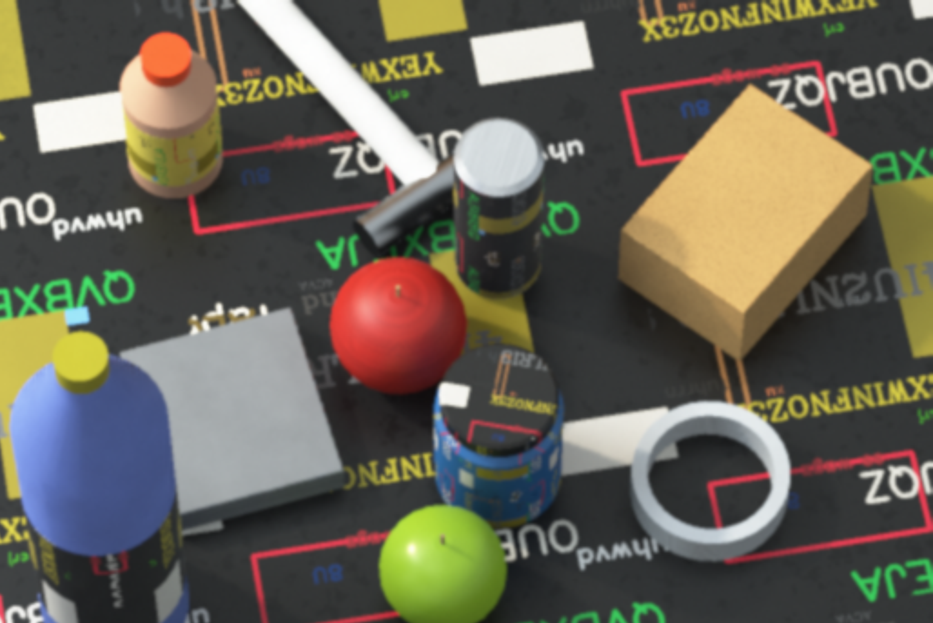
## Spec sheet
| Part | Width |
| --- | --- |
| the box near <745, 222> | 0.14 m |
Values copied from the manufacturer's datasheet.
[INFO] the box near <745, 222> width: 0.14 m
